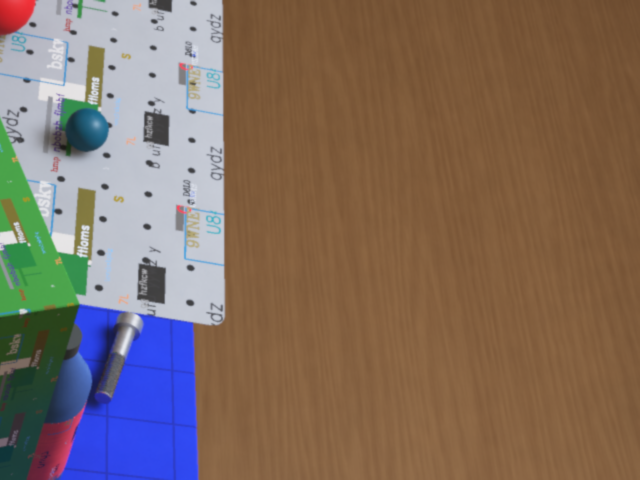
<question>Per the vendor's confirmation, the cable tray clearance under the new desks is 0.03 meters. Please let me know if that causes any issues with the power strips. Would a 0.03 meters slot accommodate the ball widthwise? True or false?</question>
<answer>False</answer>
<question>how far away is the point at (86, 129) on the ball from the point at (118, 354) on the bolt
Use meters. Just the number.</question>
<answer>0.26</answer>
